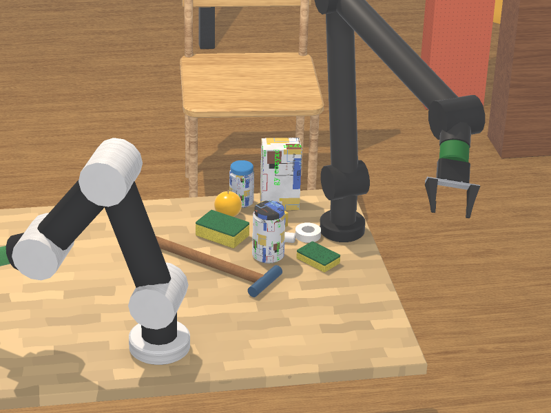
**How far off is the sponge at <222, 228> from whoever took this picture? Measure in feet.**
Approximately 11.4 ft.

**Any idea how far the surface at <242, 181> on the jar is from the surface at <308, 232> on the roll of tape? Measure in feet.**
Approximately 0.7 ft.

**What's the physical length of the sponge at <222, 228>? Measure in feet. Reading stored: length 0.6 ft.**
0.6 ft.

